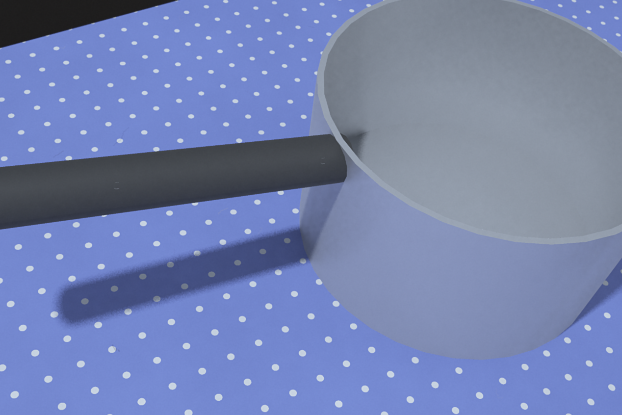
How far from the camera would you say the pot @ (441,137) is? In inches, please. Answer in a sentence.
Along the camera's viewing axis, the pot @ (441,137) is 19in out.
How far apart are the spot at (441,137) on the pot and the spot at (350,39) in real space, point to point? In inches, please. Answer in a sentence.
The distance from the spot at (441,137) on the pot to the spot at (350,39) is 4.2in.
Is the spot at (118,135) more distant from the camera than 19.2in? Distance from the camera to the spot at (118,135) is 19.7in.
yes
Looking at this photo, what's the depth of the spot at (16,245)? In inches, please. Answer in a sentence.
The camera is separated from the spot at (16,245) by 17.2in.
